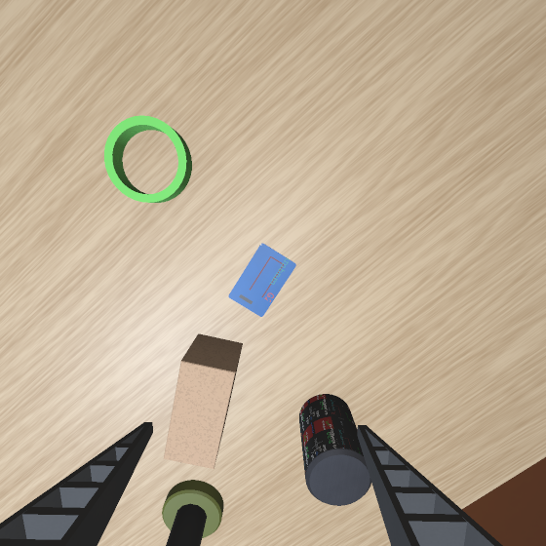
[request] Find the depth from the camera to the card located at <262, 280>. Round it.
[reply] approximately 41cm
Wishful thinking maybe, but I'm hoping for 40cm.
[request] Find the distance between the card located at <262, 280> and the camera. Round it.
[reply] approximately 41cm
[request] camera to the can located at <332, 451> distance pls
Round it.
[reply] approximately 33cm
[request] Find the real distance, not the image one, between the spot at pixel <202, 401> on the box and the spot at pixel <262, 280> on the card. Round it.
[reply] approximately 16cm
